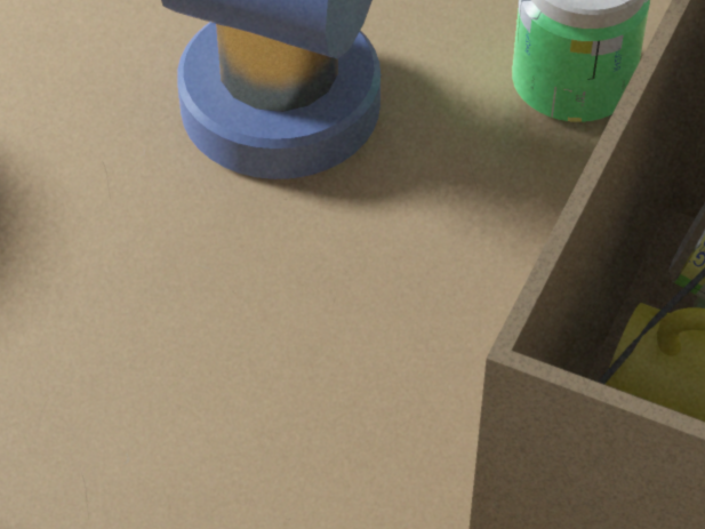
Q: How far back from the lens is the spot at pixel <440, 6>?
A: Maybe 46.5in.
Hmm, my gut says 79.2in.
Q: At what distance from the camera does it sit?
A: It's roughly 46.5in from the lens.
